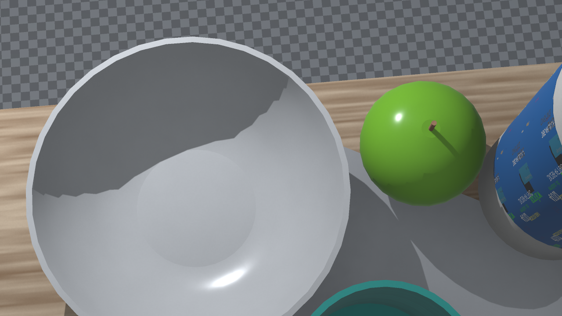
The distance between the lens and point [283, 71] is 48.9 centimeters.
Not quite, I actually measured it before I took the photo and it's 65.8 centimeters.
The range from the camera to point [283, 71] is 65.8 centimeters.
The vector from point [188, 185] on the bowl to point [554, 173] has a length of 27.5 centimeters.
